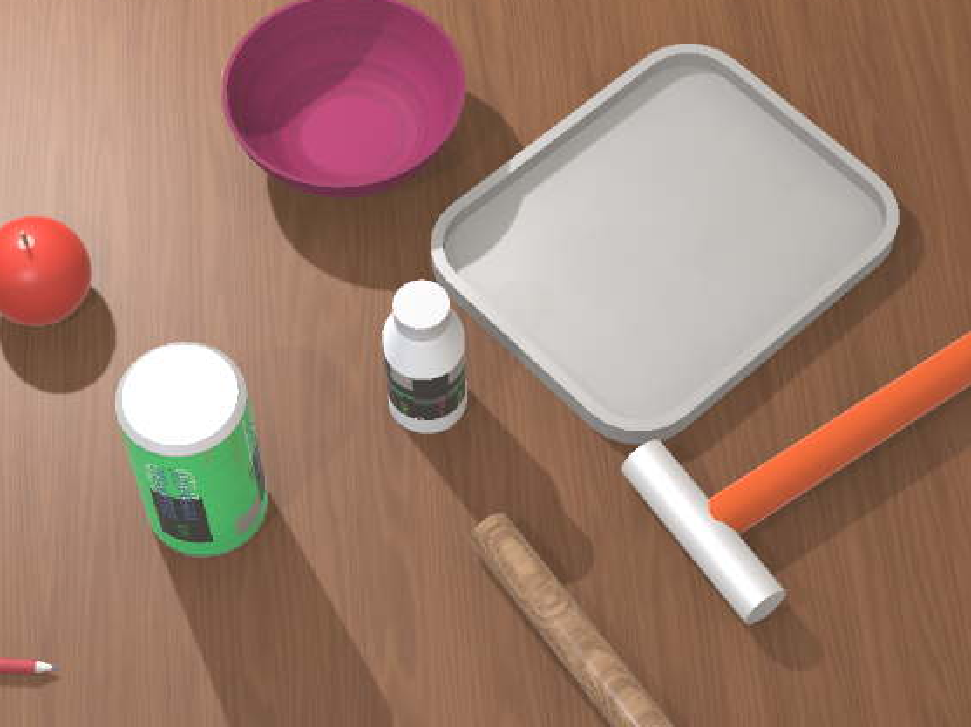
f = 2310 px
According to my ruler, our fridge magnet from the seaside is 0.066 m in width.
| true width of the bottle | 0.04 m |
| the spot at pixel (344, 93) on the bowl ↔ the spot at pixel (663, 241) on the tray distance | 0.22 m |
